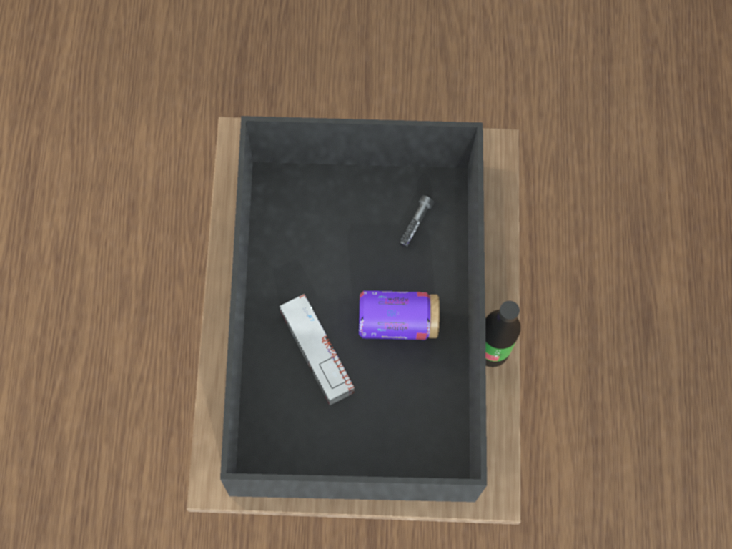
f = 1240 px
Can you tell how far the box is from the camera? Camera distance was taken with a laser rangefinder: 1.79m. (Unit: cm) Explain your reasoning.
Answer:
Depth = 179.0 cm (your figure)
No estimate is needed, so the answer is 179.0 cm.
